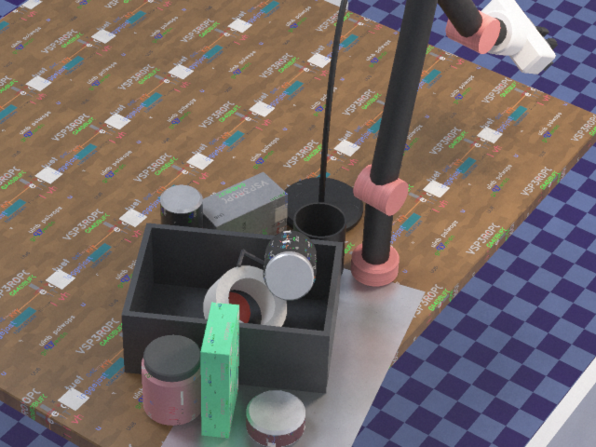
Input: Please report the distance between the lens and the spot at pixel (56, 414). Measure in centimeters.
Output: Looks like 246 cm.
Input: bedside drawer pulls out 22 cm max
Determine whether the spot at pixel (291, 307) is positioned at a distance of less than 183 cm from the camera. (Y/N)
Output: N
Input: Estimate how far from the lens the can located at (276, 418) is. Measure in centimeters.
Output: 242 cm or so.
